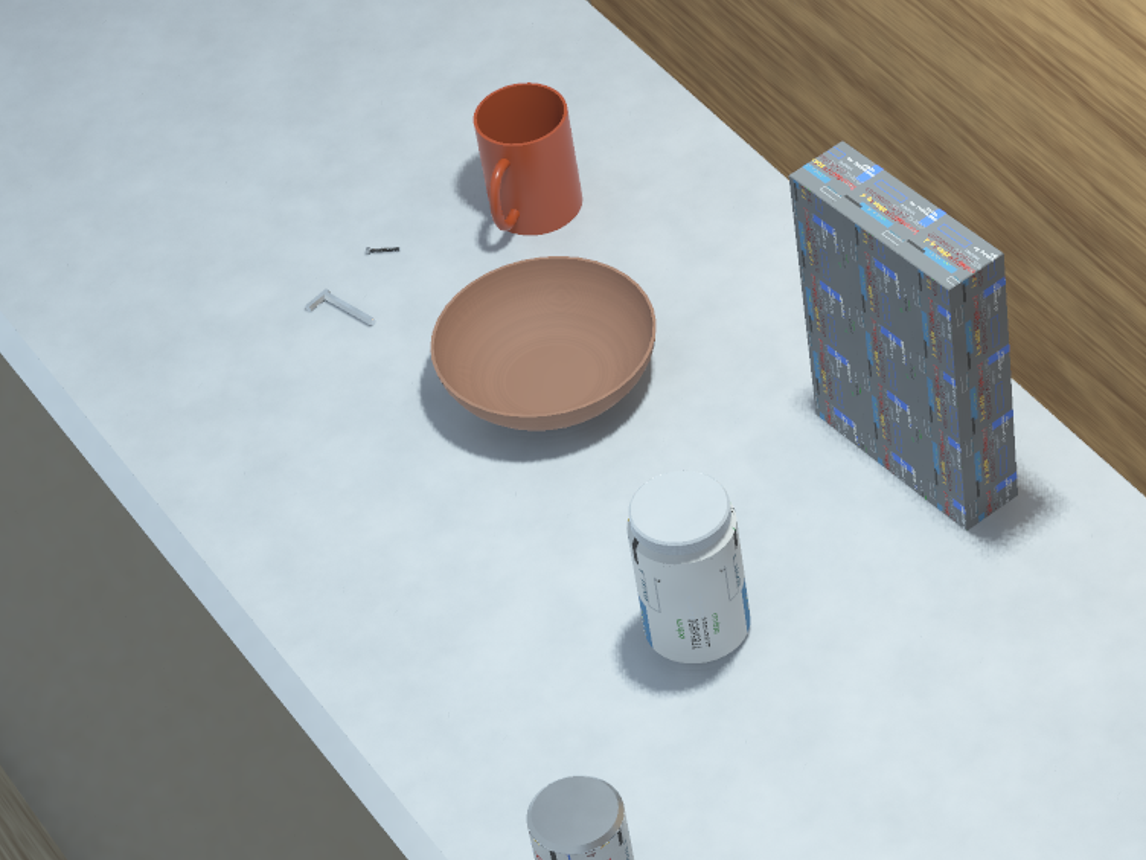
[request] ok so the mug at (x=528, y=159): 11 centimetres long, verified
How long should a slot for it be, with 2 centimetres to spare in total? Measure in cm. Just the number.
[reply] 13
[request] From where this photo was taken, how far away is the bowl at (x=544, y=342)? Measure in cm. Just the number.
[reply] 256
